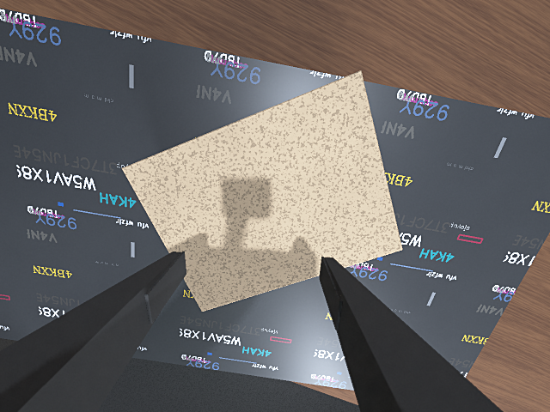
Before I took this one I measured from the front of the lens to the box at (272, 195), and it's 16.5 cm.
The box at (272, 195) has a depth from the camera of 16.5 cm.
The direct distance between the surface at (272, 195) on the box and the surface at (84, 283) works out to 27.6 cm.
